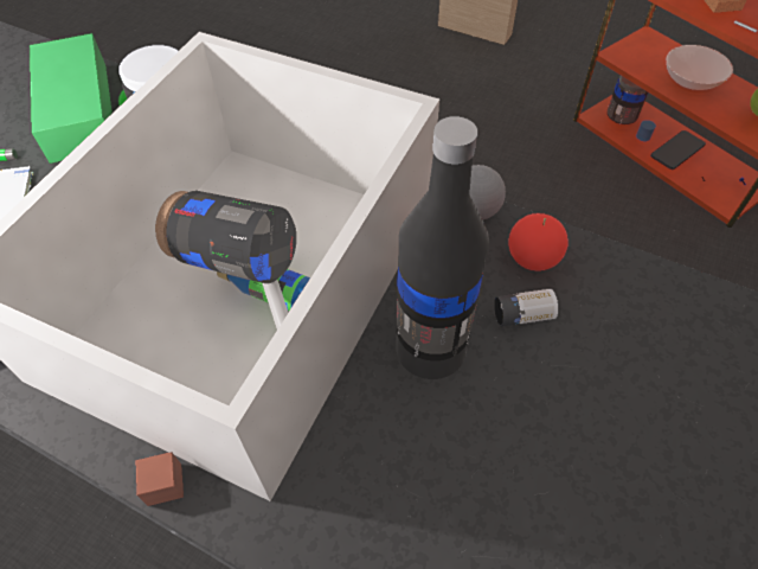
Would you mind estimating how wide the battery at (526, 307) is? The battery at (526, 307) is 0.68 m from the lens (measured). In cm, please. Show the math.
Distance ≈ 68.0 cm (from the question)
Edges: (524, 293), (528, 322)
Size in the image = √((528 − 524)² + (322 − 293)²) = 29 px
Focal length ≈ 630 px
Actual size = distance × size in the image ÷ focal length = 68.0 × 29 ÷ 630 = 3.1 cm
